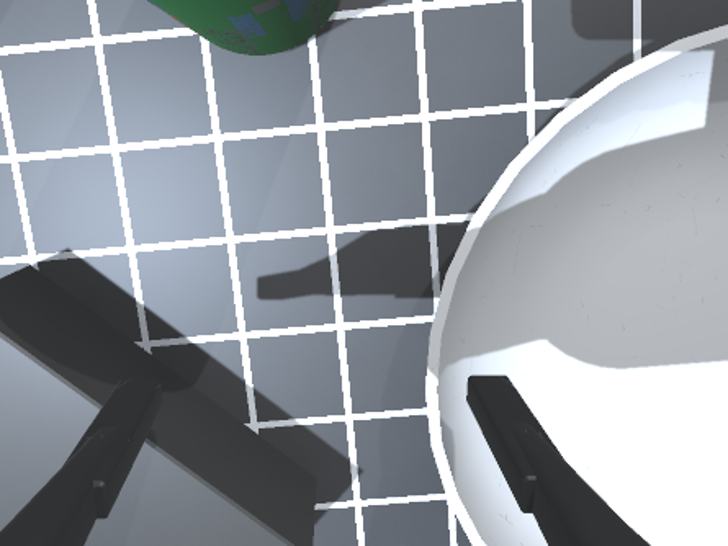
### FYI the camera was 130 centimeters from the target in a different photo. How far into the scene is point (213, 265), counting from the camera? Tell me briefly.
Roughly 20 centimeters.

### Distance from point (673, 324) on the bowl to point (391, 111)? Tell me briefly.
Roughly 11.1 centimeters in a straight line.

